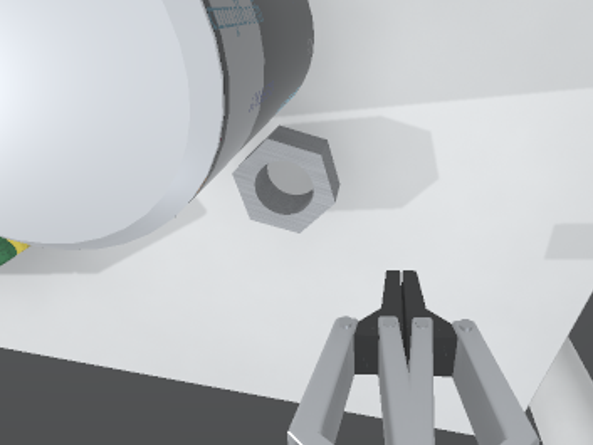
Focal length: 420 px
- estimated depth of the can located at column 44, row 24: 0.072 metres
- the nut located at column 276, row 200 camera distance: 0.192 metres
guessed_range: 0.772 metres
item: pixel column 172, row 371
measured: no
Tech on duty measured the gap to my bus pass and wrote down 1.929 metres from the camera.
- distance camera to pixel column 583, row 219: 0.176 metres
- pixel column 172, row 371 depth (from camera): 0.276 metres
